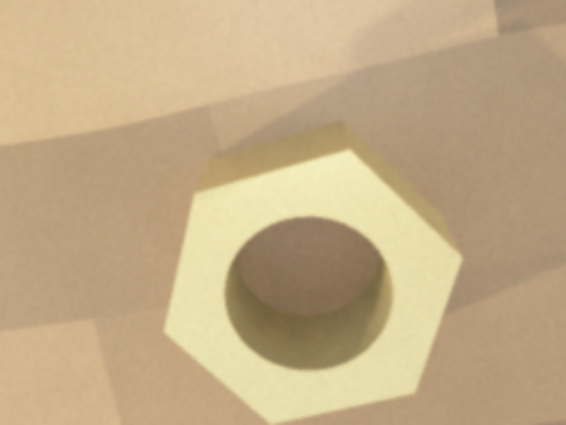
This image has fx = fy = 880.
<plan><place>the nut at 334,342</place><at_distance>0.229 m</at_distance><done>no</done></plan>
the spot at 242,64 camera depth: 0.138 m
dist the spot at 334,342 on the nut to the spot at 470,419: 0.034 m
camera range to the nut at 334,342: 0.139 m
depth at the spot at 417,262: 0.126 m
